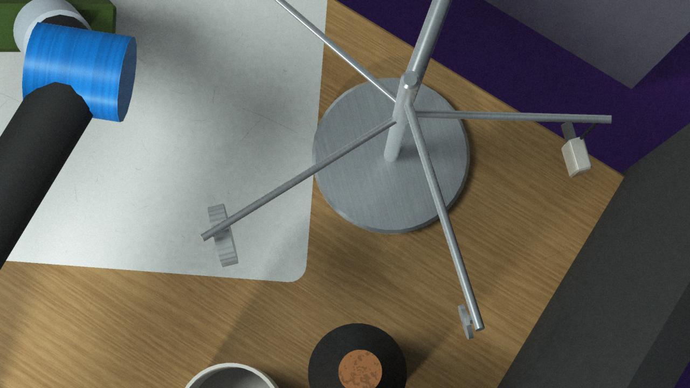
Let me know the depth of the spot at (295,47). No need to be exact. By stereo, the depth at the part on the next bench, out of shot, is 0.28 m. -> The spot at (295,47) sits about 1.35 m away.
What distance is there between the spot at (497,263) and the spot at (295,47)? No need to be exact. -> Around 0.27 m, point to point.
